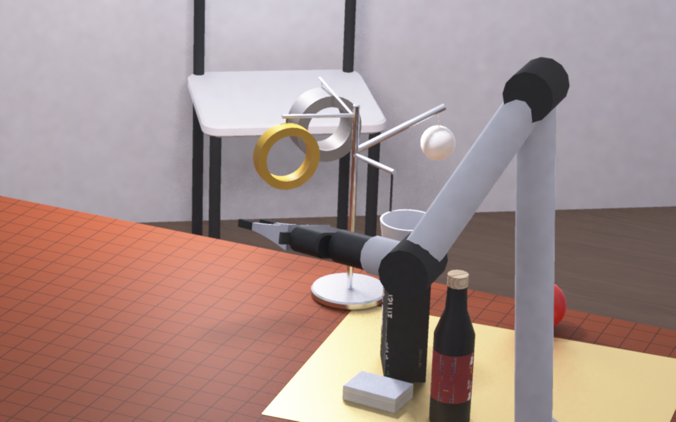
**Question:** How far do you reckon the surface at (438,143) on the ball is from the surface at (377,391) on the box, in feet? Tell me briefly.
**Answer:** The distance is about 1.6 feet.

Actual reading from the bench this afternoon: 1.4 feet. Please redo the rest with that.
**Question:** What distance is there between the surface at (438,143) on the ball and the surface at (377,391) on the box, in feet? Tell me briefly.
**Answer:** The stated value is 1.4 feet.

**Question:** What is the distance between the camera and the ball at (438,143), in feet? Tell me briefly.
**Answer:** Depth: 9.4 feet.

